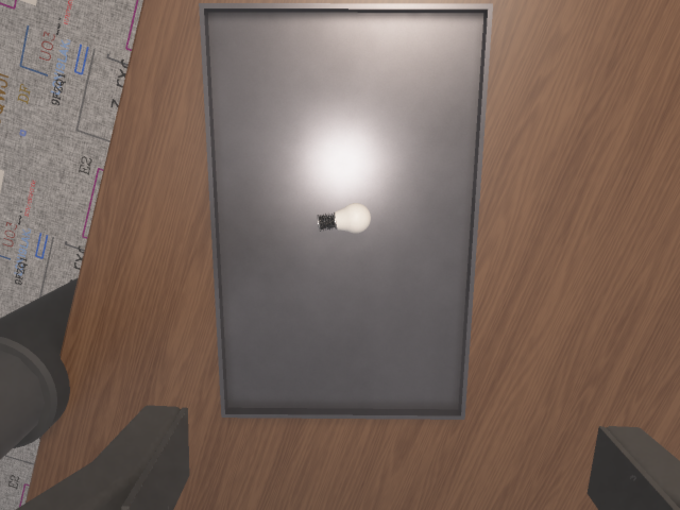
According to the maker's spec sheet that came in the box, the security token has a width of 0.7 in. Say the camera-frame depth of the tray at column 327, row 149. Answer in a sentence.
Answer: Seen from the camera, the tray at column 327, row 149 lies at a depth of 13 in.
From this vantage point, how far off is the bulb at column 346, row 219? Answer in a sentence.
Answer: The scene depth at the bulb at column 346, row 219 is 12.7 in.
